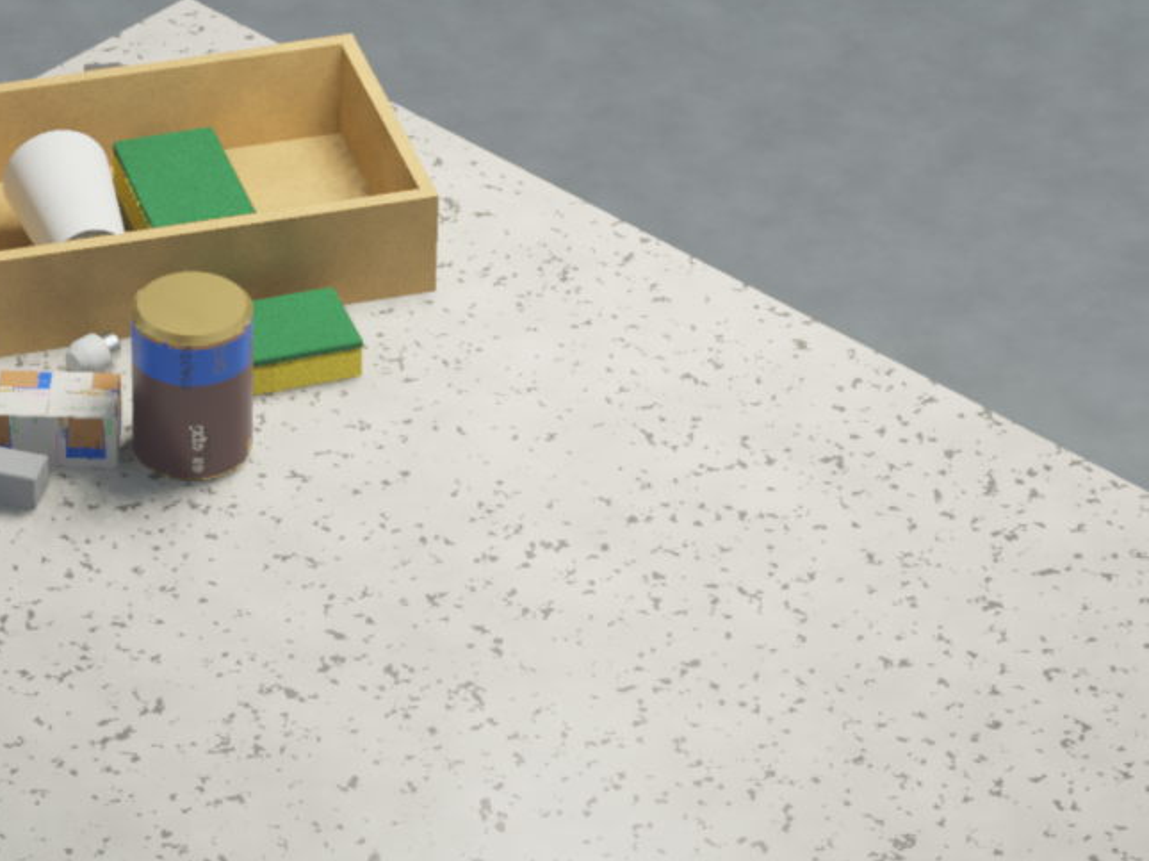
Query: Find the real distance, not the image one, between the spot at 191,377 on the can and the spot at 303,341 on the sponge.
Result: approximately 0.5 ft
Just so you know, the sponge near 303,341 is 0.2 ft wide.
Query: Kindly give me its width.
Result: 0.2 ft
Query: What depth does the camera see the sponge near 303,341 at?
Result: approximately 8.6 ft
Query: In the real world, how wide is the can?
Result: approximately 0.2 ft
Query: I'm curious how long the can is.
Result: approximately 0.4 ft
